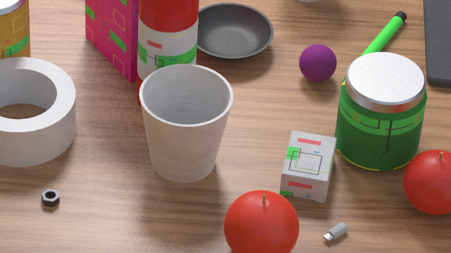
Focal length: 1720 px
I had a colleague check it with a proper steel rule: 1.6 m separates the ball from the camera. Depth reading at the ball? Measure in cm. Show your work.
Distance from the camera ≈ 160.0 cm (as stated)
So the depth is 160.0 cm.
